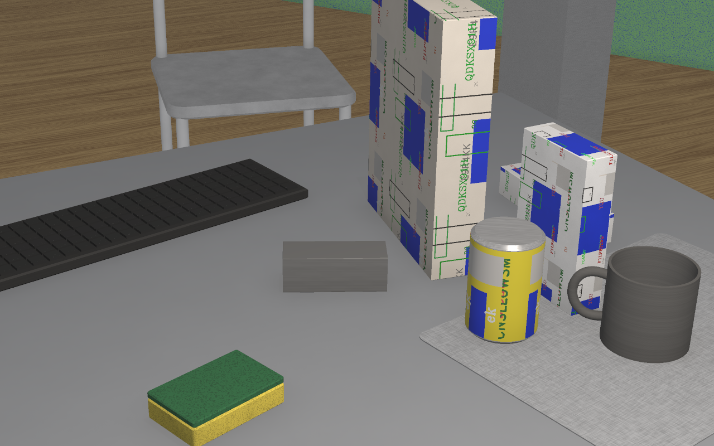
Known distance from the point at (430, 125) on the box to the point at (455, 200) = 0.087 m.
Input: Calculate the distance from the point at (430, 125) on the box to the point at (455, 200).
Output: 0.087 m
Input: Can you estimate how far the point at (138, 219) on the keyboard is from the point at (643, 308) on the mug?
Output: approximately 0.605 m
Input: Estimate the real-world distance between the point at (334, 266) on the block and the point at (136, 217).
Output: approximately 0.287 m
